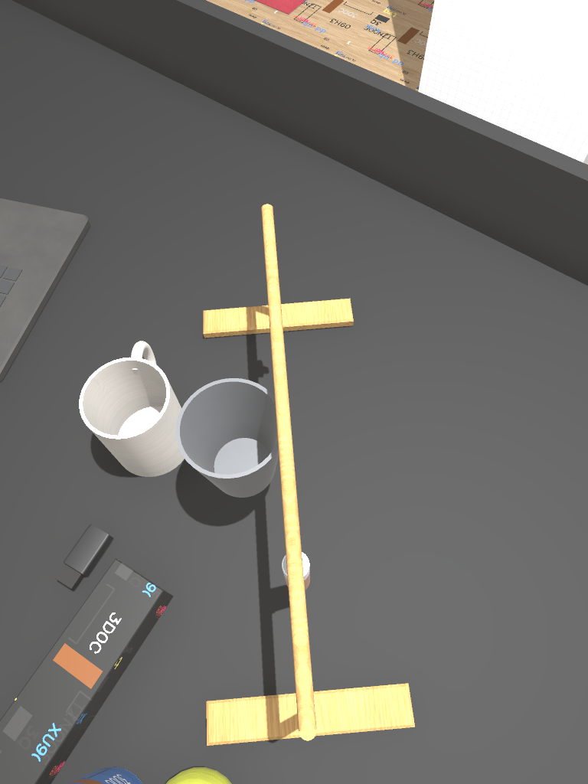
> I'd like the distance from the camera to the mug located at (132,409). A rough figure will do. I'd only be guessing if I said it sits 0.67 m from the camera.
0.56 m
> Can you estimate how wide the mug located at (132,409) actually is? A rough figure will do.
0.07 m
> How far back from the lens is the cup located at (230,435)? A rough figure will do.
0.5 m
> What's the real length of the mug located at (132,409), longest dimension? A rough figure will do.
0.12 m
